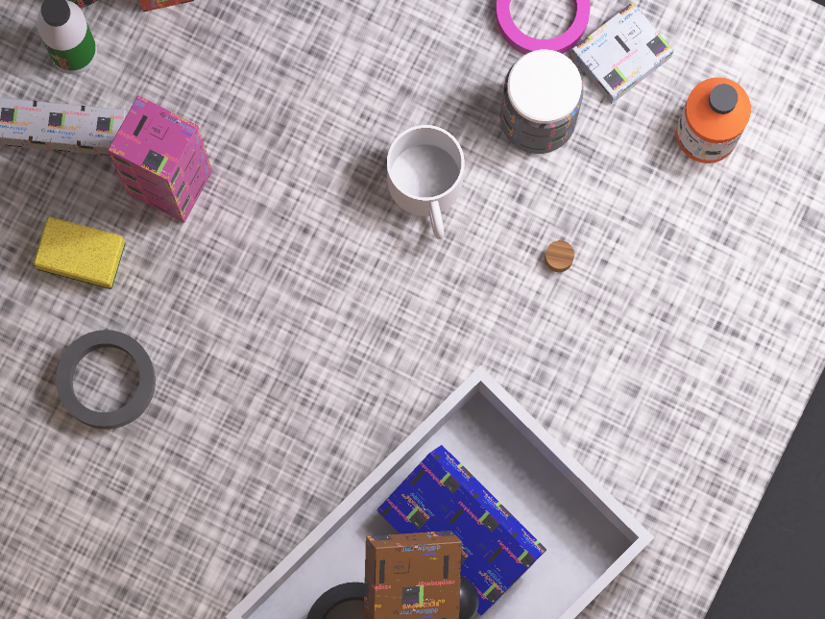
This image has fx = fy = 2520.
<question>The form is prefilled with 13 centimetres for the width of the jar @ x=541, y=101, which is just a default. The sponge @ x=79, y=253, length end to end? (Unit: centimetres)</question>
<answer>approximately 9 centimeters</answer>
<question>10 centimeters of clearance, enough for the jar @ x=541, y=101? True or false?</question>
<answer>true</answer>
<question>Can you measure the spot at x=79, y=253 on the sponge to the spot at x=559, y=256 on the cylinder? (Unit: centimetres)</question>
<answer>approximately 53 centimeters</answer>
